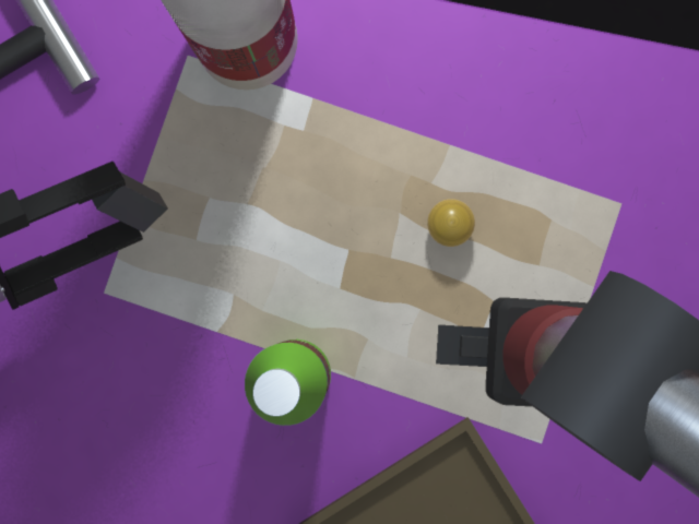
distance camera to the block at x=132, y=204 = 36 inches
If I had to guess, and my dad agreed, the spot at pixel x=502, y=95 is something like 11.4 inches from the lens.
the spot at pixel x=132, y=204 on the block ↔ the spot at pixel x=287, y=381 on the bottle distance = 8.9 inches
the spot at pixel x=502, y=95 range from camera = 39.9 inches
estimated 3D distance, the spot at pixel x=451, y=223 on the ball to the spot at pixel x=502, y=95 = 5.1 inches
